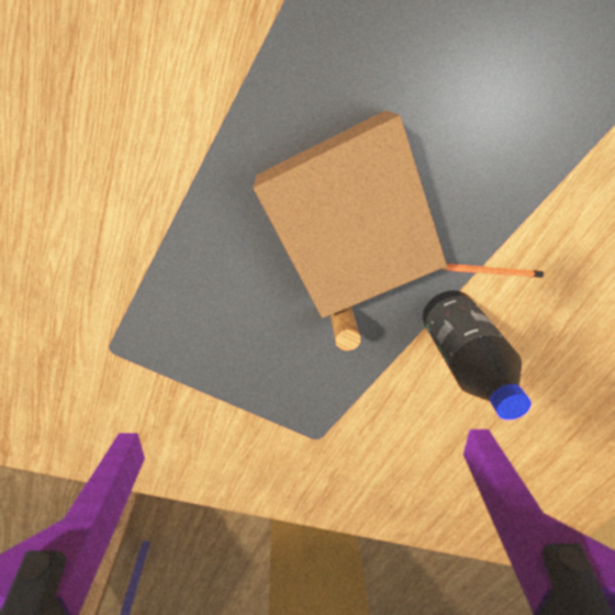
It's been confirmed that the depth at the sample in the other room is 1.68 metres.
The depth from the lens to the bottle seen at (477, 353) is 0.372 metres.
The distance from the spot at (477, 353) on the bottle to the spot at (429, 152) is 0.199 metres.
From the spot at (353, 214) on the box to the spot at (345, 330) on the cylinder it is 0.117 metres.
